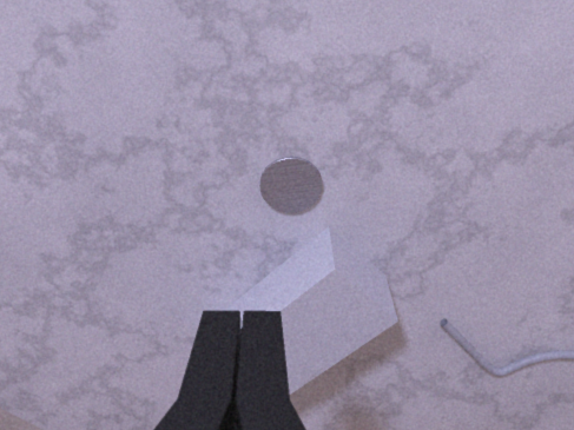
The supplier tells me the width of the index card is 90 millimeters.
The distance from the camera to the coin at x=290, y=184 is 219 millimeters.
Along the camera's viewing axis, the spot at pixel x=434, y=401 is 294 millimeters out.
